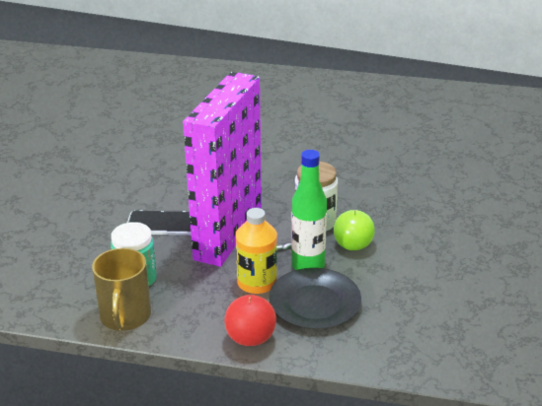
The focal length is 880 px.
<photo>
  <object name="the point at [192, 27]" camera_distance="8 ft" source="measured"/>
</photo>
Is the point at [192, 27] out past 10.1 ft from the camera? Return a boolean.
False

